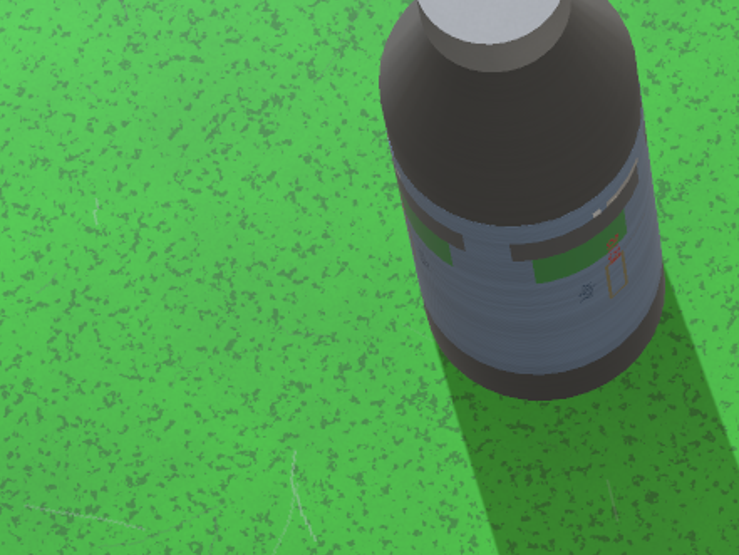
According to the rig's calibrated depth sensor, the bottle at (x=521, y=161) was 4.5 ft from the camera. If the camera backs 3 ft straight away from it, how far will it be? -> 7.5 ft.
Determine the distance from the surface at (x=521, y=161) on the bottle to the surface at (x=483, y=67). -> 0.1 ft.
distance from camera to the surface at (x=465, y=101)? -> 4.5 ft.
